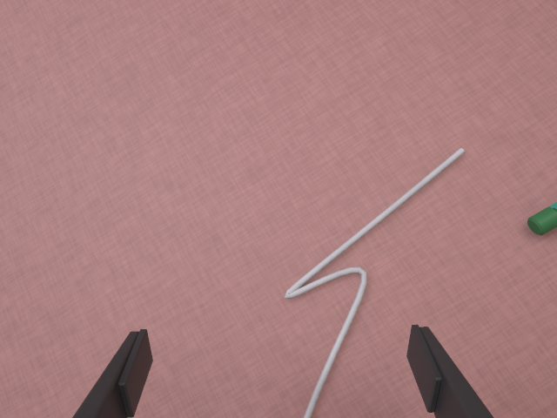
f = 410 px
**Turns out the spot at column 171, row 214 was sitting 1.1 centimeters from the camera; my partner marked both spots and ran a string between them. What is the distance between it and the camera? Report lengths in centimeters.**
It looks closer to 24 centimeters, so I'd double-check that 1.1 centimeters.

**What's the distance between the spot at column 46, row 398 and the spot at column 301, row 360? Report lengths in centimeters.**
14.3 centimeters

